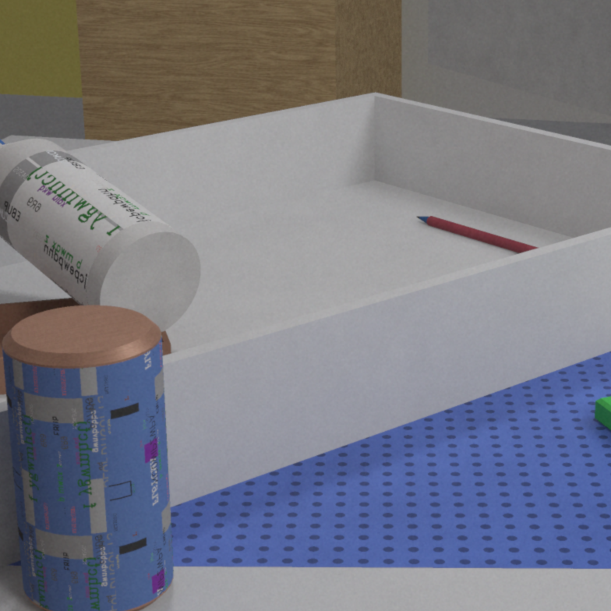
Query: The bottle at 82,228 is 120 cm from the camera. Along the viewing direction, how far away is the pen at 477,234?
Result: 152.5 cm
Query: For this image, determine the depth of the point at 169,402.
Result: 99.1 cm
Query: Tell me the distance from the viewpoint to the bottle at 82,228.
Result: 120 cm
